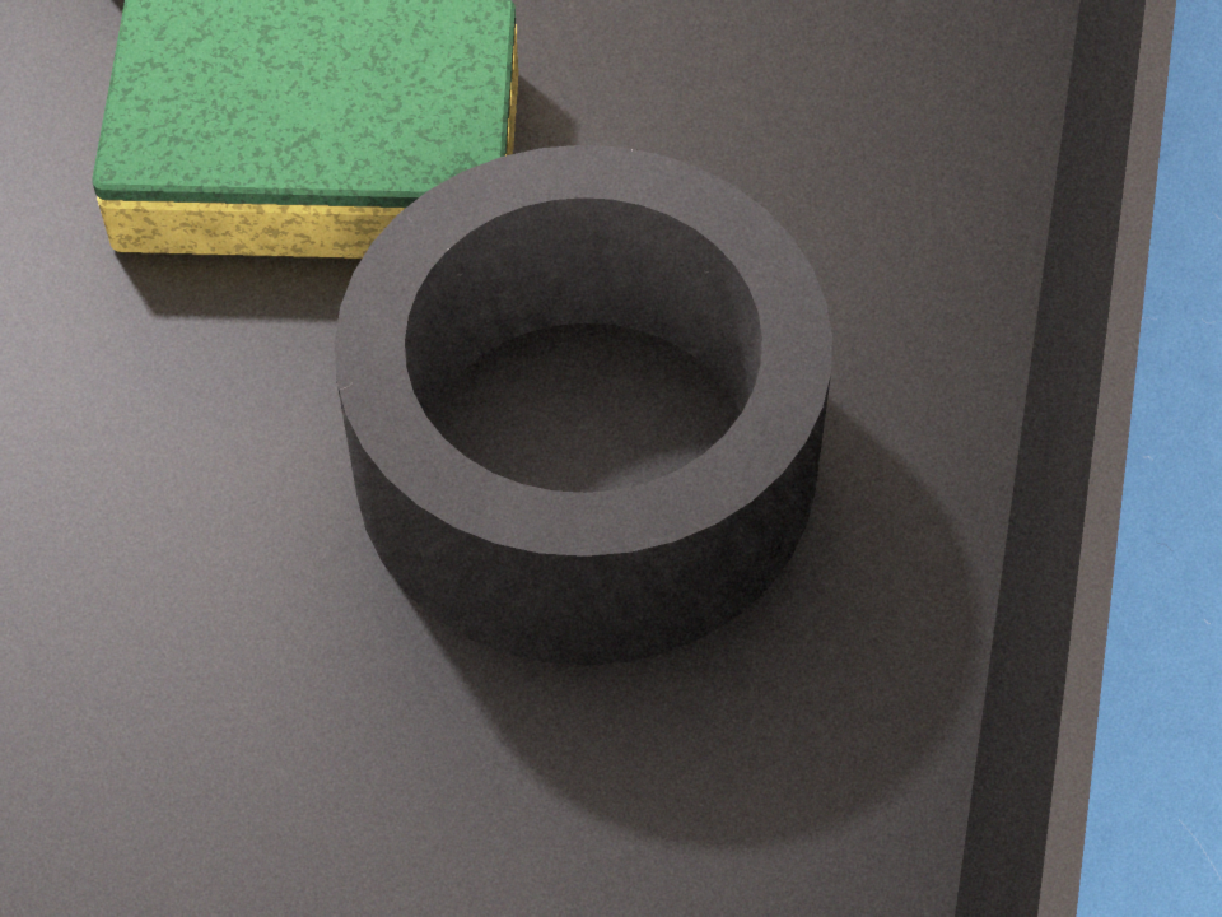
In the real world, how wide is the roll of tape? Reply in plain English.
Close to 10.1 cm.
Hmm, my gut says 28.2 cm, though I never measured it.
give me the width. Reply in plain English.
I'd say 10.1 cm.
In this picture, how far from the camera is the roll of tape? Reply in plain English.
Around 56.3 cm.
